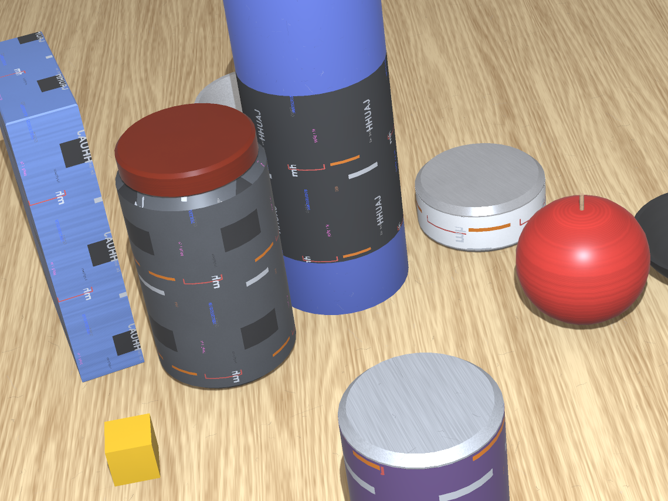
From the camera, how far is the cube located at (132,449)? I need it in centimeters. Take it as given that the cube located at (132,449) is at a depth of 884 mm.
You said it's 88.4 cm.
